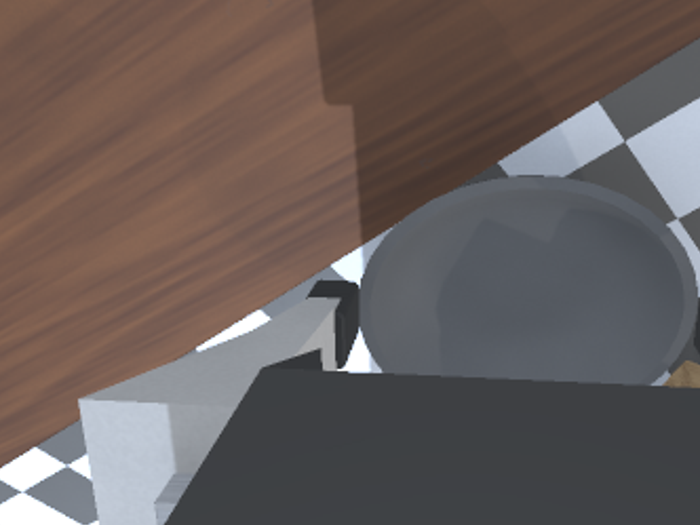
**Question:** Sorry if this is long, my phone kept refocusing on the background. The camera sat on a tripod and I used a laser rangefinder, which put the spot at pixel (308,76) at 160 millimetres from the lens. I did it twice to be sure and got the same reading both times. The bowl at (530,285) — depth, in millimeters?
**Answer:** 185 millimeters

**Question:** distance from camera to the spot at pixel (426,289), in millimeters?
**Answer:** 191 millimeters

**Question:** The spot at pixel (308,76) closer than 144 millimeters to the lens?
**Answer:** no

